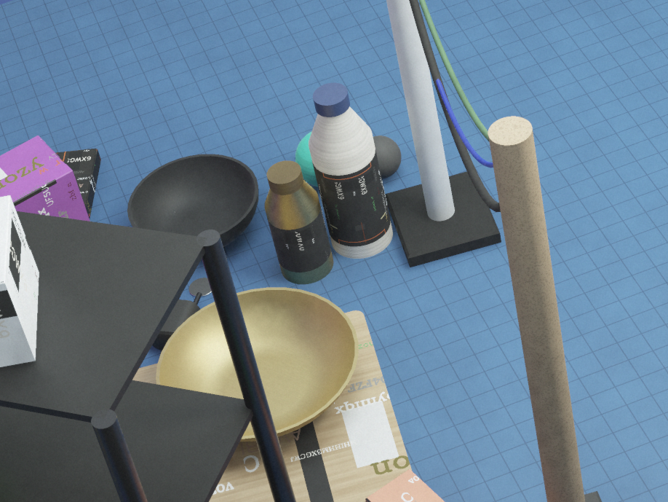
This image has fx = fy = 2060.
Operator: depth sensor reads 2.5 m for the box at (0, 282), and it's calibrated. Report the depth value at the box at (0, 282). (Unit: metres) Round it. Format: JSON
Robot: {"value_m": 2.5}
